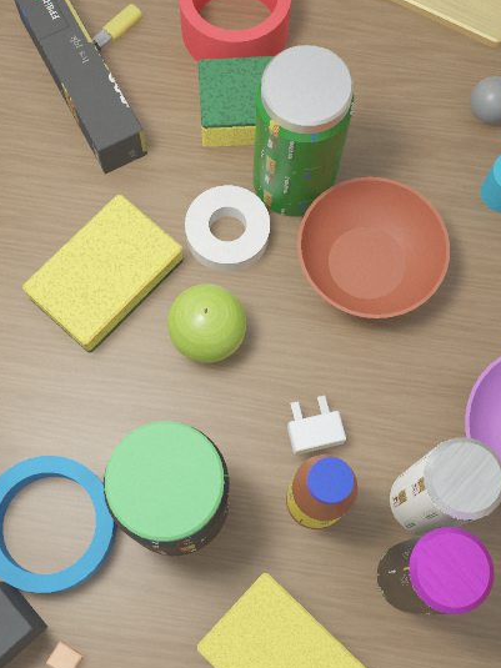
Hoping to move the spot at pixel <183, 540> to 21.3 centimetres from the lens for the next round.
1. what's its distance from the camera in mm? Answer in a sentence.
The camera is separated from the spot at pixel <183, 540> by 573 millimeters.
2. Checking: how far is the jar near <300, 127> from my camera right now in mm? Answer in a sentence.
Measured from the camera, the jar near <300, 127> is 621 millimeters away.
